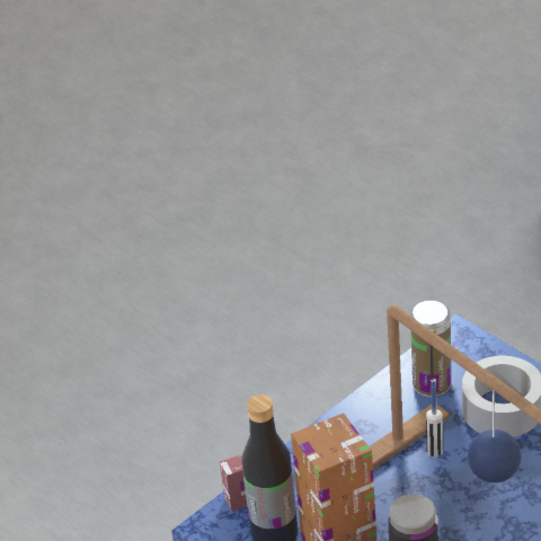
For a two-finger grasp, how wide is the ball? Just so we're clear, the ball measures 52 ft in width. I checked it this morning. Roughly 0.2 ft. The 52 ft figure must have the wrong number or unit.
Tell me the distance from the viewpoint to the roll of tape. 8.3 ft
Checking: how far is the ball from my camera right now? 7.7 ft
